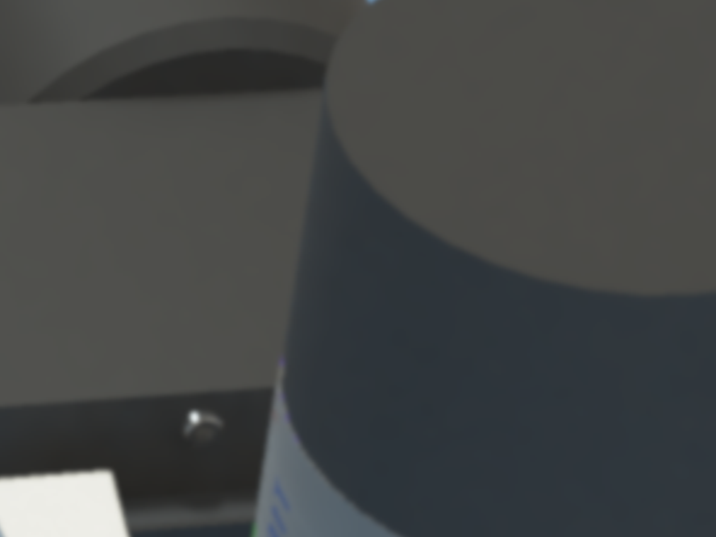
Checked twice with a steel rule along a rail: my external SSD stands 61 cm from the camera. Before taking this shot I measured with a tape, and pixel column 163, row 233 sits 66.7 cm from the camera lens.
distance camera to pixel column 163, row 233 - 66.7 cm
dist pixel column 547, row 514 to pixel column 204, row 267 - 13.3 cm
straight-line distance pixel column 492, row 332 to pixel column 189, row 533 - 13.1 cm
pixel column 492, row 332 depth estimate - 52.7 cm
